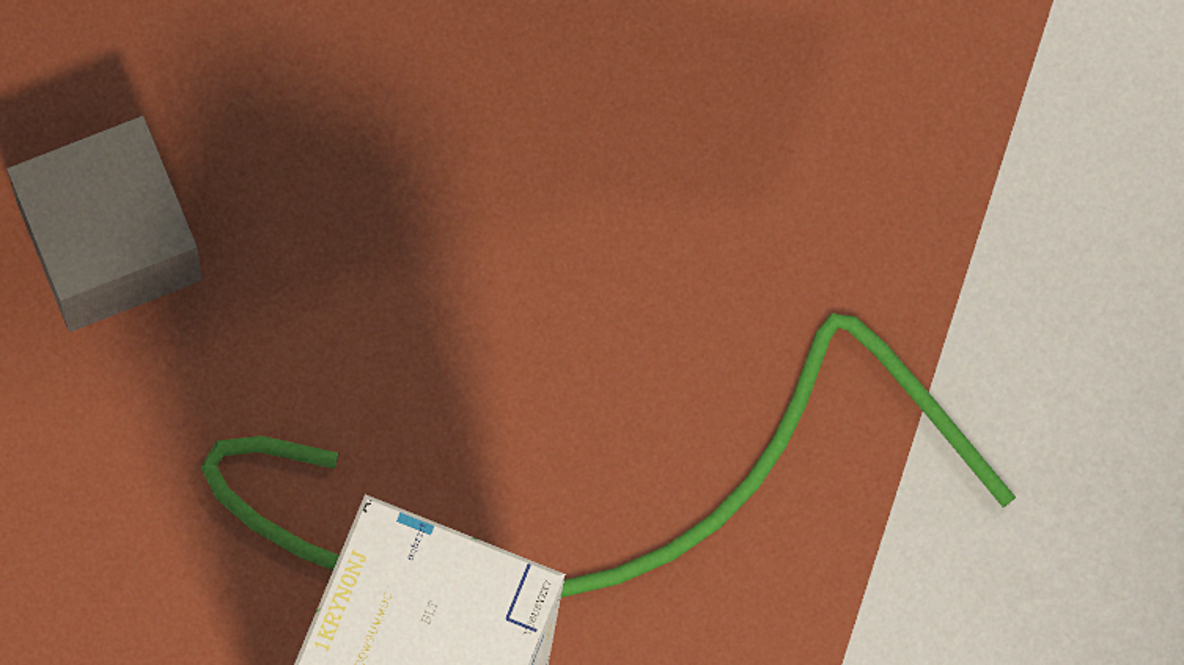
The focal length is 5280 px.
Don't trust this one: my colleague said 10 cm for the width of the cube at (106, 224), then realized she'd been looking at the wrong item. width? 3.1 cm
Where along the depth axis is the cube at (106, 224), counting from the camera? 111.7 cm
